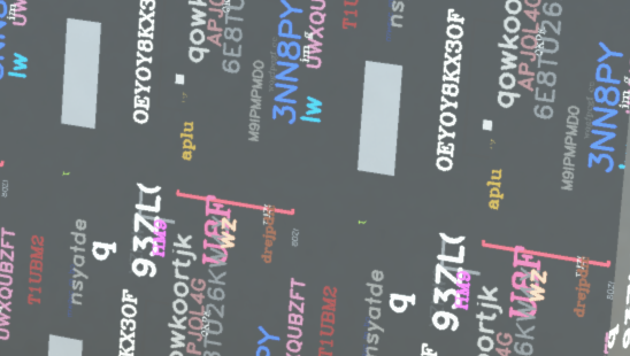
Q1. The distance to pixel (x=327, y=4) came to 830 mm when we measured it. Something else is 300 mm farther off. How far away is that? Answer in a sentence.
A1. That would be 1130 mm.

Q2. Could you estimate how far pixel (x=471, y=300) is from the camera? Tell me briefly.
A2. 826 mm.

